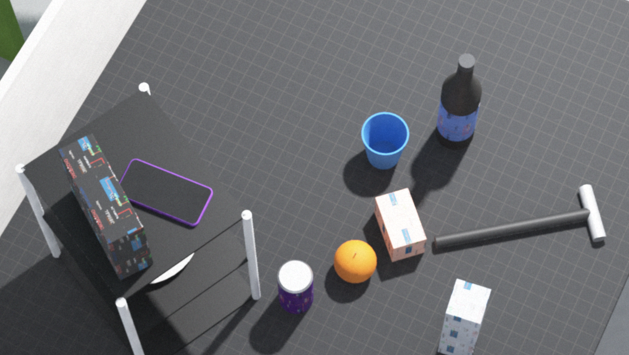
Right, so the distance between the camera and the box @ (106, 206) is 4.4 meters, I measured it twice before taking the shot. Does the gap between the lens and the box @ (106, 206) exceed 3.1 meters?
Yes.
